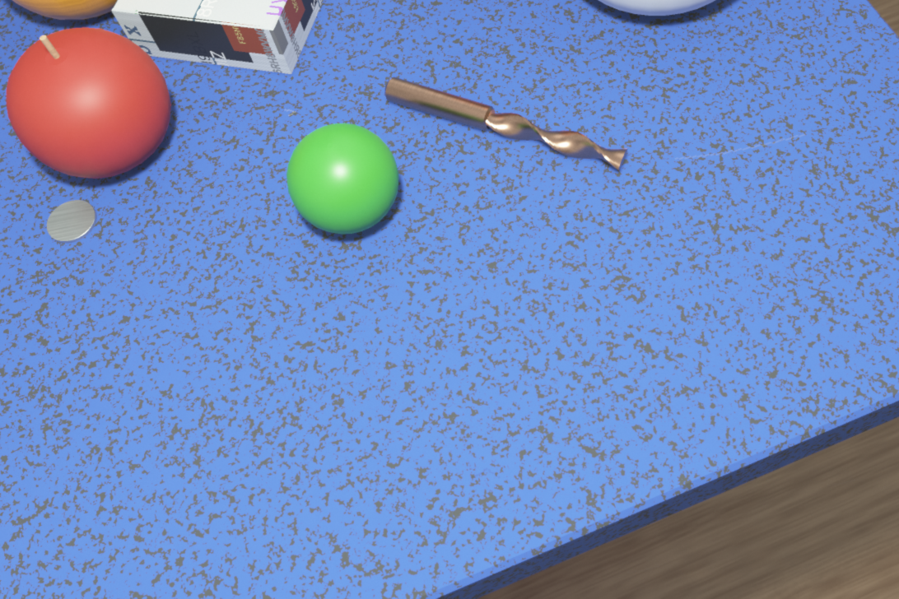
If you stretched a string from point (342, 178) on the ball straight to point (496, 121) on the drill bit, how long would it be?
Approximately 7.8 cm
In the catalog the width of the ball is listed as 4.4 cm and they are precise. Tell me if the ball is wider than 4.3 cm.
Yes
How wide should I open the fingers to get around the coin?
Approximately 2.1 cm
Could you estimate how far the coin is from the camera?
Approximately 40.9 cm
